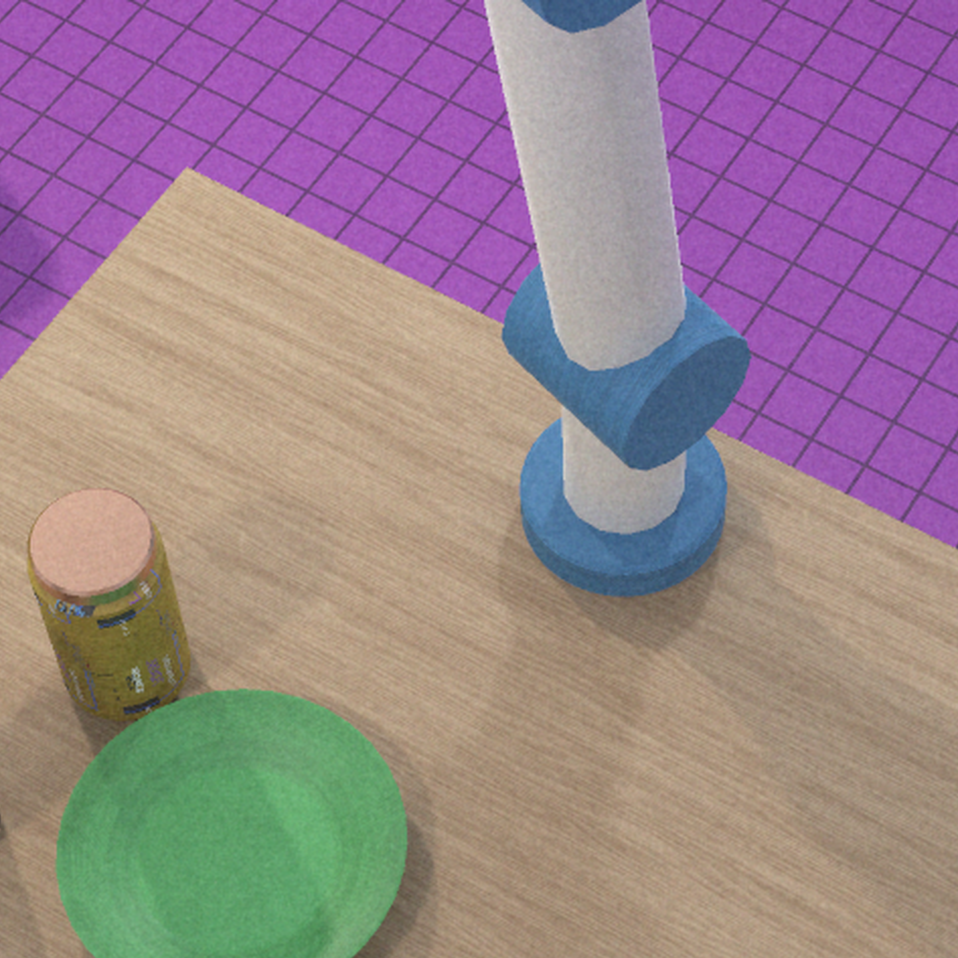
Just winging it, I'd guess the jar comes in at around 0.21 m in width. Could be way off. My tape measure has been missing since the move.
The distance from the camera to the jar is 1.59 m.
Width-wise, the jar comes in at 0.08 m.
